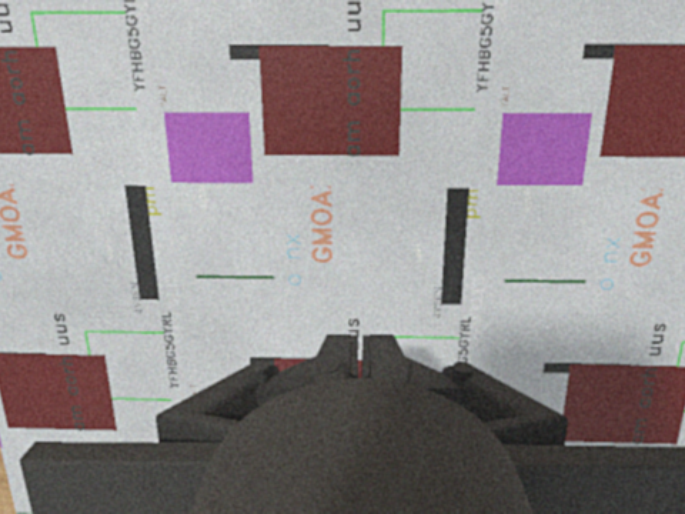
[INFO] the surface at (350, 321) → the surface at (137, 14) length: 11 cm
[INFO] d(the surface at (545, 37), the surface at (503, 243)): 6 cm
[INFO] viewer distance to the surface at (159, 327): 18 cm
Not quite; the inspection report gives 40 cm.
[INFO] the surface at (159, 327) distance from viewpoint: 40 cm
